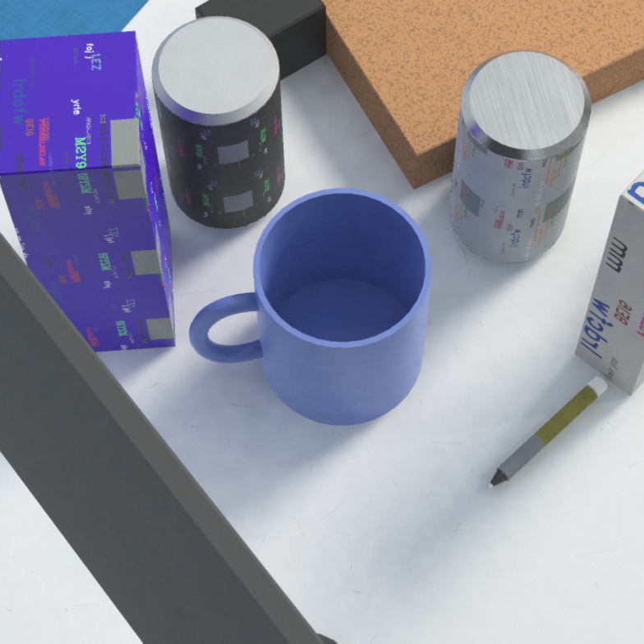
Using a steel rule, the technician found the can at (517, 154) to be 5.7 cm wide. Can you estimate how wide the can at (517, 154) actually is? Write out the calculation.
Actual size ≈ 5.7 cm (as stated)
There's nothing to calculate: the width is 5.7 cm.
